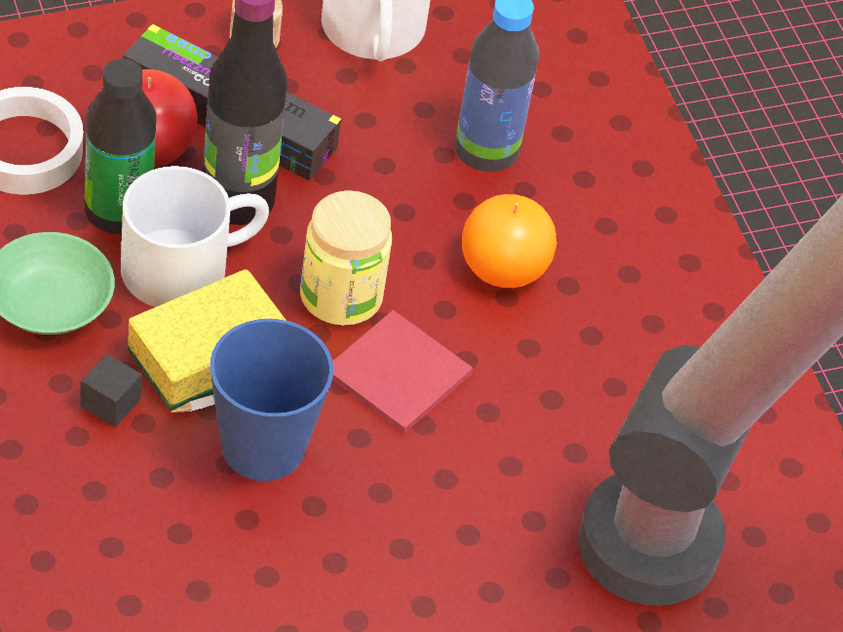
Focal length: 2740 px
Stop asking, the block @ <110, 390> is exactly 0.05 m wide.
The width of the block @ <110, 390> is 0.05 m.
